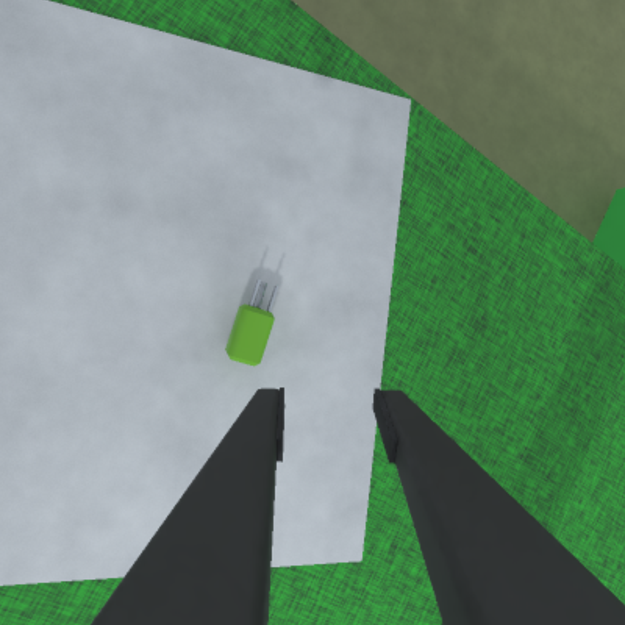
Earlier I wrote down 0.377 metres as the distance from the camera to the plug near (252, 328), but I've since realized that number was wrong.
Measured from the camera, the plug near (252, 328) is 0.232 metres away.
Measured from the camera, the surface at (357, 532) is 0.297 metres away.
